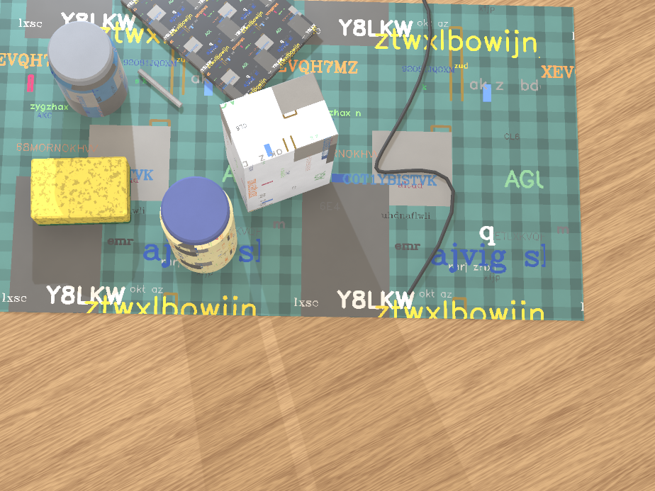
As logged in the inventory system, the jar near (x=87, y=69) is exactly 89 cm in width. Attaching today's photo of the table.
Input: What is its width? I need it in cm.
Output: About 6.7 cm, going by the photo. Is 89 cm a typo?
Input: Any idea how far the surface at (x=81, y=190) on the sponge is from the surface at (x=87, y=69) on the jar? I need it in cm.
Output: They're about 12.7 cm apart.
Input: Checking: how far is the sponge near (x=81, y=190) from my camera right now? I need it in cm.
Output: I'd estimate 107.6 cm.
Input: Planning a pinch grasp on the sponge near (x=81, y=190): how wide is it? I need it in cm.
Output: 6.9 cm
